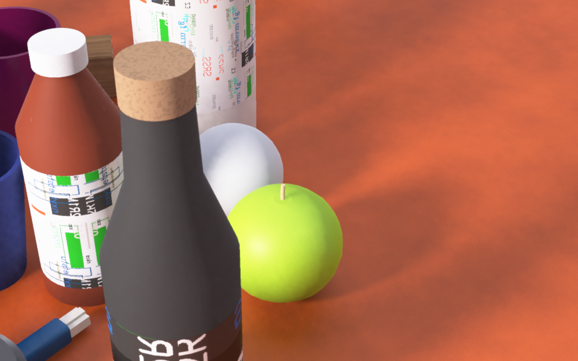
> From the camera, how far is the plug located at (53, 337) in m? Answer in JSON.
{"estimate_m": 0.531}
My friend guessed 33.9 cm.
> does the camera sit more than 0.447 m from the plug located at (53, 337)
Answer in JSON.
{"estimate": true}
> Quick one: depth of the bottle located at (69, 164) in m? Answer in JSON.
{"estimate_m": 0.507}
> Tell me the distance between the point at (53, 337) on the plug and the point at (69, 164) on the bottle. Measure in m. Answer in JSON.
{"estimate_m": 0.101}
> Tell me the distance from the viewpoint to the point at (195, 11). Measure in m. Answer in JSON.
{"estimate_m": 0.622}
